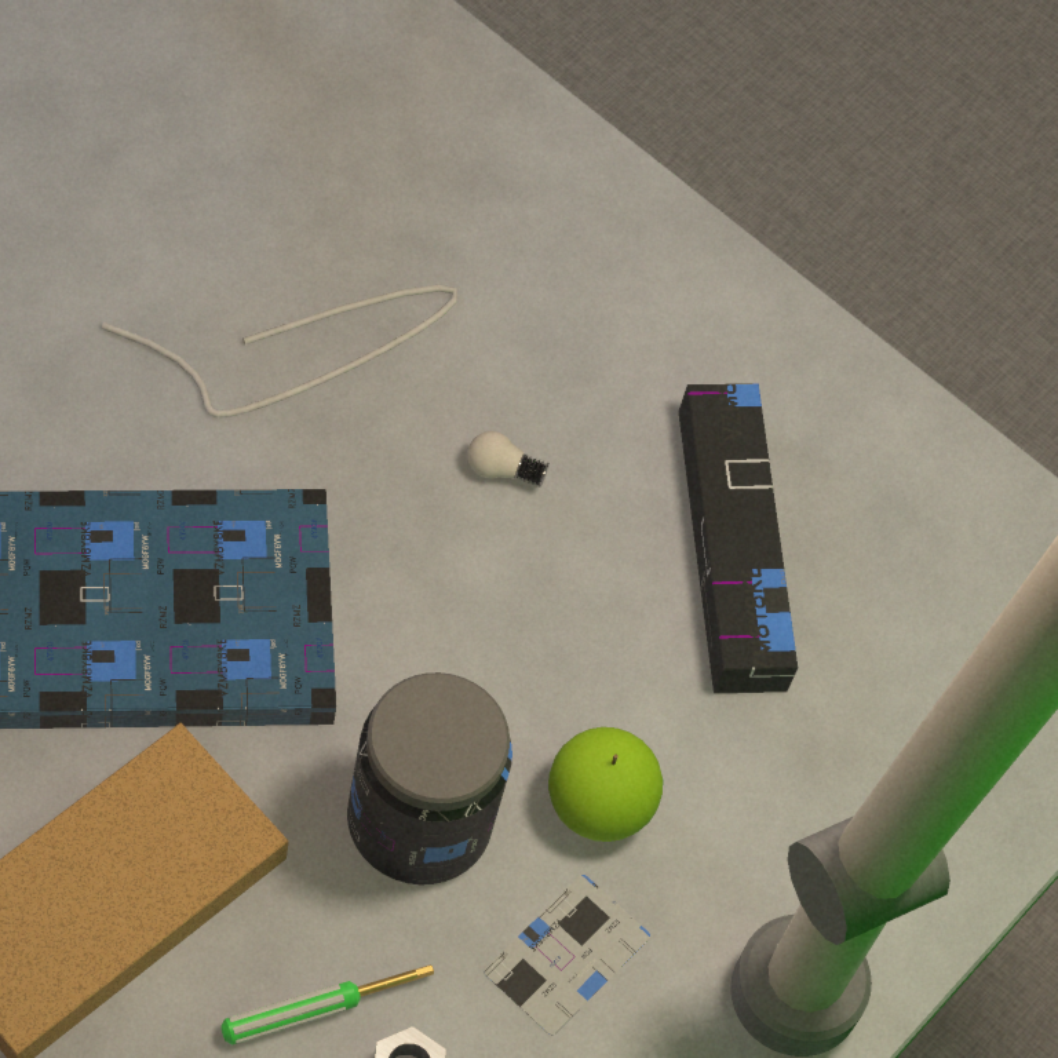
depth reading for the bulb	1.93 m
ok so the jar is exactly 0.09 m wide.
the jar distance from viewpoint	1.88 m
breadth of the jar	0.09 m
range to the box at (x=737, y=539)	2.08 m
